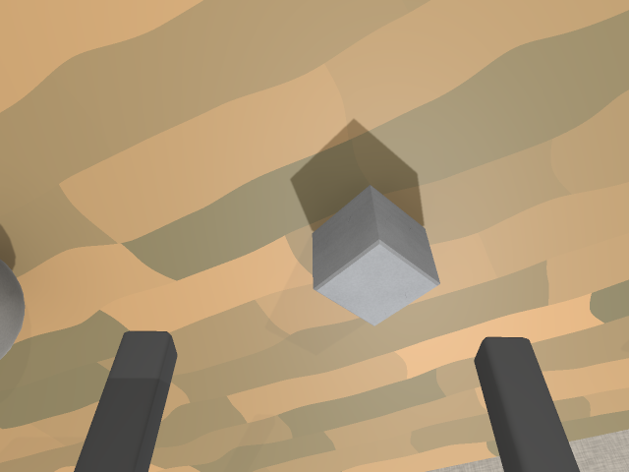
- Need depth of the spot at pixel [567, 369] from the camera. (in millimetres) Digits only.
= 269
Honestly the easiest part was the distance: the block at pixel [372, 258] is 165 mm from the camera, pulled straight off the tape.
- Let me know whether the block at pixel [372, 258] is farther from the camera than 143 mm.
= yes
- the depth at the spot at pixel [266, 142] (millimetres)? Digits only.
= 172
